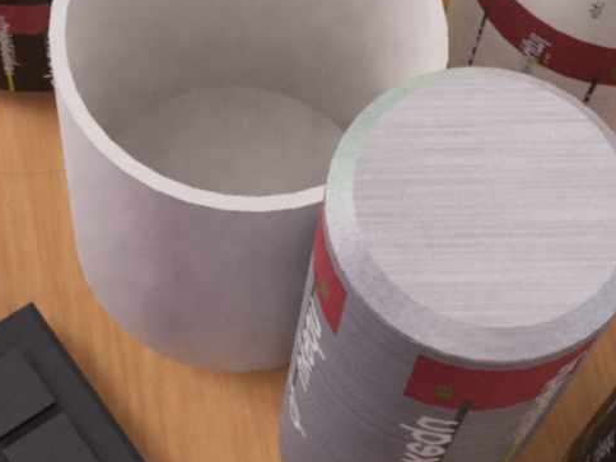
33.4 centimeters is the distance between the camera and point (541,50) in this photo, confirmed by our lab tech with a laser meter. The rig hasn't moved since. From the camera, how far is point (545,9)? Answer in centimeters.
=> The depth of point (545,9) is 32.2 centimeters.
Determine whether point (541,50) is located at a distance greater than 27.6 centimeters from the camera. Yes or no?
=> Yes.
